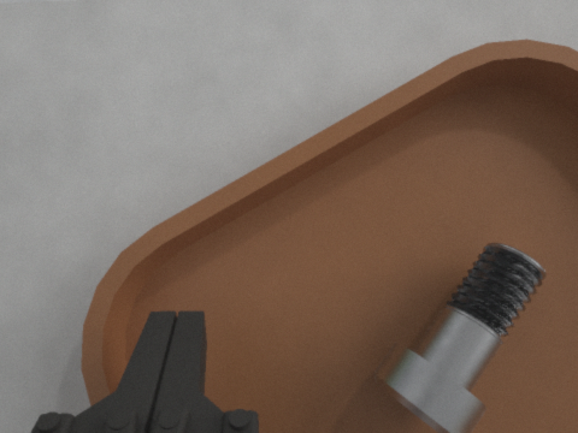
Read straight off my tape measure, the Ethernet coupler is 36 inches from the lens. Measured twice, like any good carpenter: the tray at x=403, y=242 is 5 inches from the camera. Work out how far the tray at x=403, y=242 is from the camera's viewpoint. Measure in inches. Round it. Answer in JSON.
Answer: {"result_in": 5}
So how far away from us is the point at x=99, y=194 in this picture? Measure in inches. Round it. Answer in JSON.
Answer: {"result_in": 5}
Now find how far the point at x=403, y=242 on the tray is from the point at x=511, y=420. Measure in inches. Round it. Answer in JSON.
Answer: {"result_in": 2}
